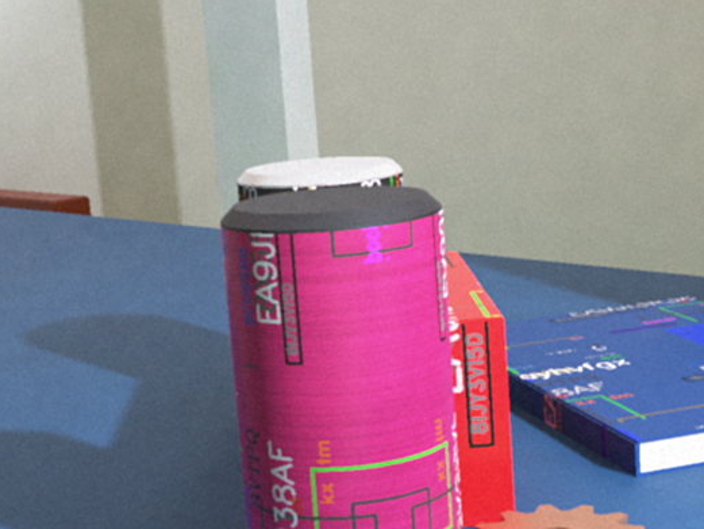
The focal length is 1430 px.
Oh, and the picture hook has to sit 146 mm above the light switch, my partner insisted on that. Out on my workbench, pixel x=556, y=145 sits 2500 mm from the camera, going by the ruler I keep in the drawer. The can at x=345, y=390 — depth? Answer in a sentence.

The scene depth at the can at x=345, y=390 is 316 mm.

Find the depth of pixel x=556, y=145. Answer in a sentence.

The range from the camera to pixel x=556, y=145 is 2500 mm.

